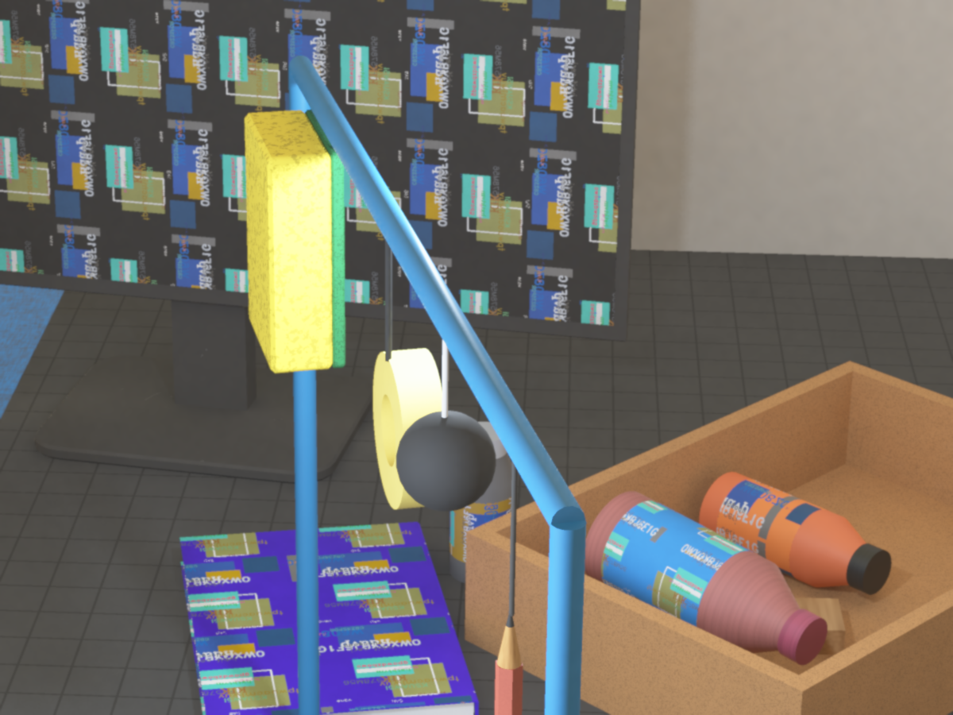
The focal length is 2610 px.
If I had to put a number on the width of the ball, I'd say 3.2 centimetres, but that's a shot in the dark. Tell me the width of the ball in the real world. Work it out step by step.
Depth ≈ 102.6 cm
Opposite edges: (410, 496), (481, 425)
Span in the image = √((481 - 410)² + (496 - 425)²) = 100 px
Actual span = depth · span in the image / focal length = 102.6 · 100 / 2610 = 3.9 cm
